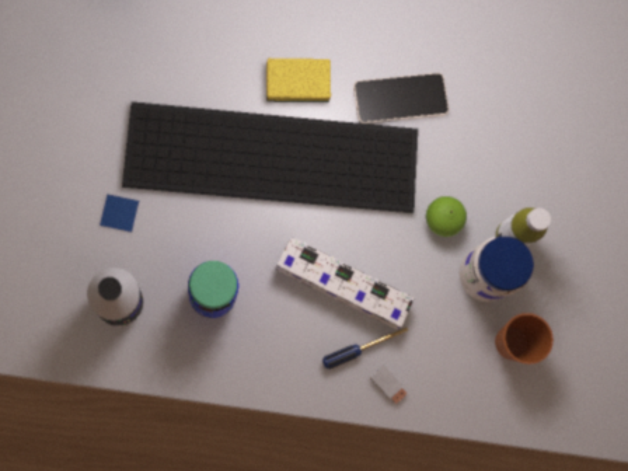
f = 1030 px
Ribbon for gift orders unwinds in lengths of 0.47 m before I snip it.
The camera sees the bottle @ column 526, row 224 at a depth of 1.45 m.
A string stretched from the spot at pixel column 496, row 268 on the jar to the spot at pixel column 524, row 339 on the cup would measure 0.16 m.
